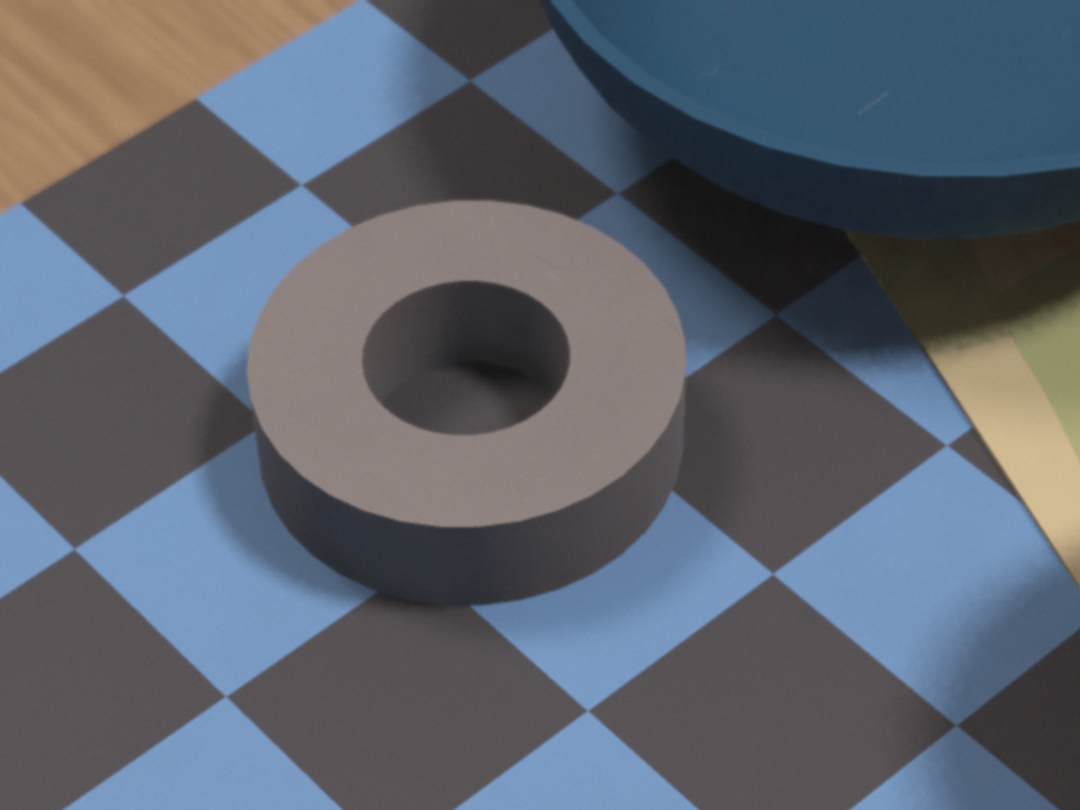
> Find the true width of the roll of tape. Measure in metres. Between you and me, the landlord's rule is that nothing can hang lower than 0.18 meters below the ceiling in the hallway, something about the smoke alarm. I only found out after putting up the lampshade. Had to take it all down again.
0.07
